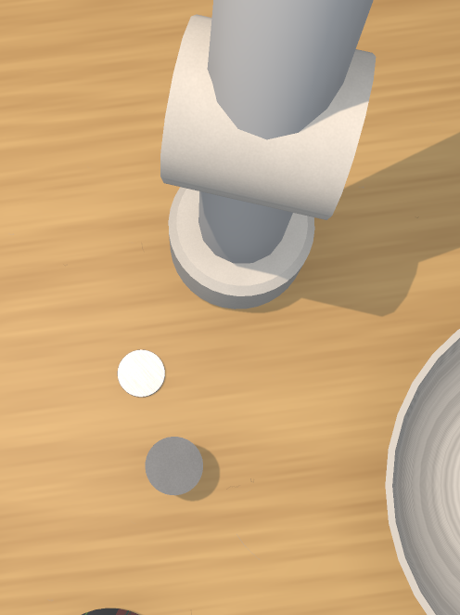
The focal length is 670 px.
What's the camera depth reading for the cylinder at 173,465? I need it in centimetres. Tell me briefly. 30 centimeters from the camera.
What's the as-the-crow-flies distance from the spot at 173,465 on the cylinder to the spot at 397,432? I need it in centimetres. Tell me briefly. About 10 centimeters, straight-line.
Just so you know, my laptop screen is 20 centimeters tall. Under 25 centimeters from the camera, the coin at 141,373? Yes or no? no
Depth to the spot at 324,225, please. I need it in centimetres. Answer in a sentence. It's 36 centimeters away.
